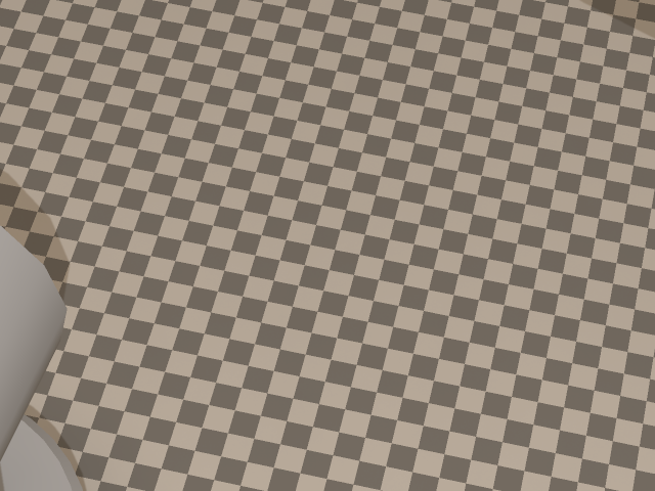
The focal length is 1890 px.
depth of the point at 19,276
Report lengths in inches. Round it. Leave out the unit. 24
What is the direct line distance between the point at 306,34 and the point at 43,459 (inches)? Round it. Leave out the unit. 10
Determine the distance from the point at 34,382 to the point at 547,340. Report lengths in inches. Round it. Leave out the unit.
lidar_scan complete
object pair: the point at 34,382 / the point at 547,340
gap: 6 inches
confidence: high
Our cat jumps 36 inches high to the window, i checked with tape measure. 6
